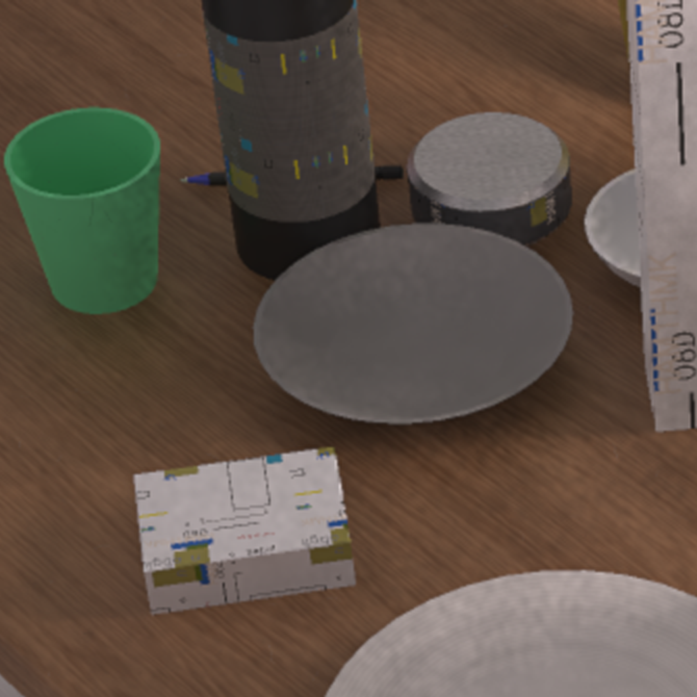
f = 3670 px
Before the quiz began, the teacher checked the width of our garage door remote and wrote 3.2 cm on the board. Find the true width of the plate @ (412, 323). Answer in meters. 0.16
